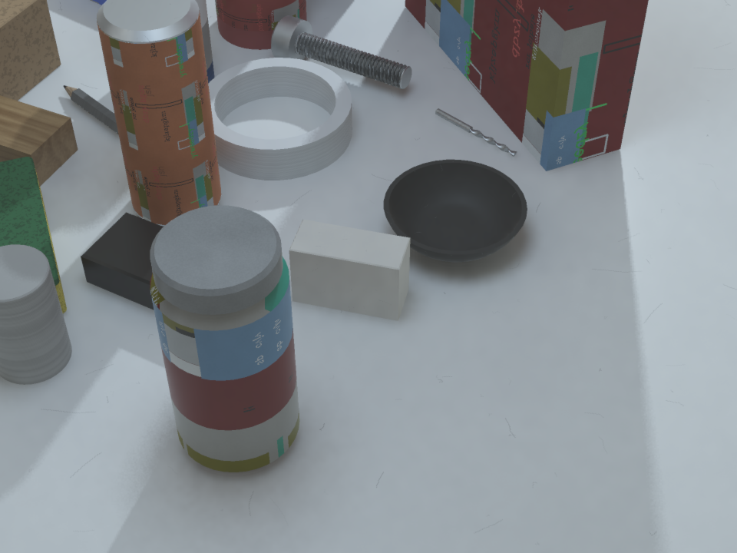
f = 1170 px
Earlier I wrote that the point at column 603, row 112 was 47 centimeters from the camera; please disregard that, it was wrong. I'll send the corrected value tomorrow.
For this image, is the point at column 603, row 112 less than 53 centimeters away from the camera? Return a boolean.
false

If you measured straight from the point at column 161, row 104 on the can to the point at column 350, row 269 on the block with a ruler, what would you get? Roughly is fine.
13 centimeters

